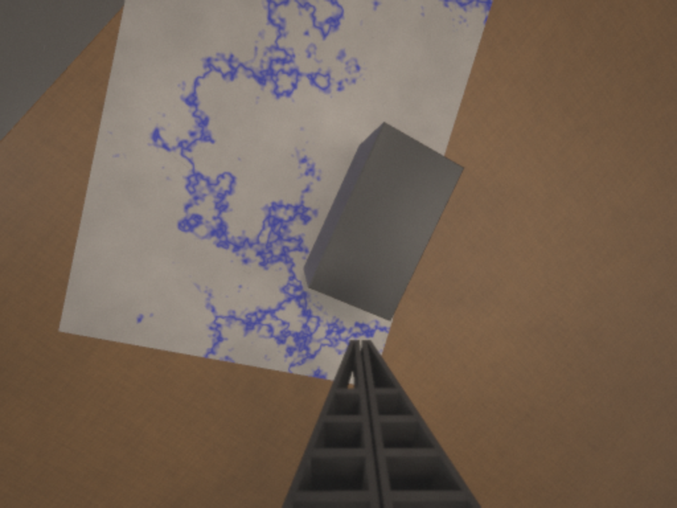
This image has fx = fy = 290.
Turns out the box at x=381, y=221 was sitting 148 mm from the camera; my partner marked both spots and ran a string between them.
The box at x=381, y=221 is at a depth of 148 mm.
